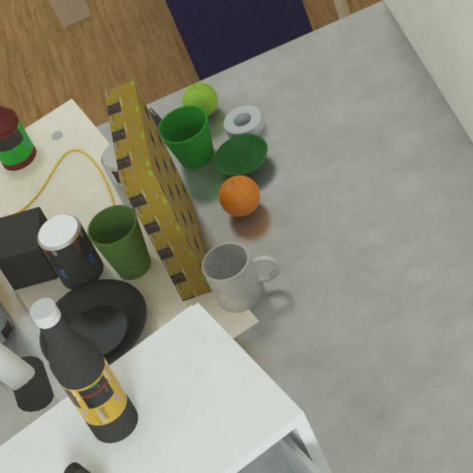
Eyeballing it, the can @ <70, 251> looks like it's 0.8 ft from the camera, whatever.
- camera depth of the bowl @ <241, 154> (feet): 7.8
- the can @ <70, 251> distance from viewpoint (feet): 7.4
